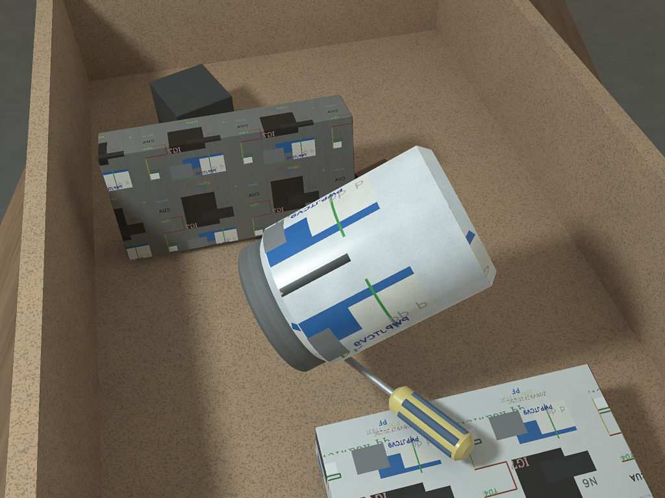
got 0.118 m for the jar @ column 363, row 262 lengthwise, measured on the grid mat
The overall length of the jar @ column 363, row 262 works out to 0.118 m.
